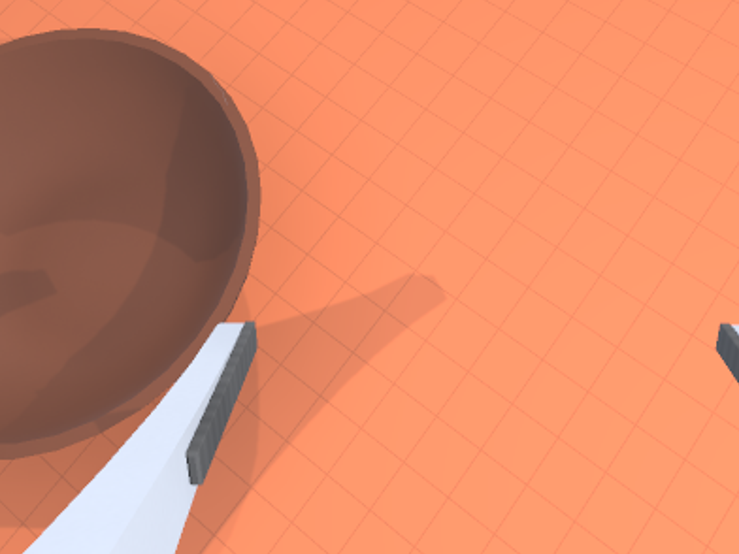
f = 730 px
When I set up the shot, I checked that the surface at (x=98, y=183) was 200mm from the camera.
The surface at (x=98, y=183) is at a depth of 200mm.
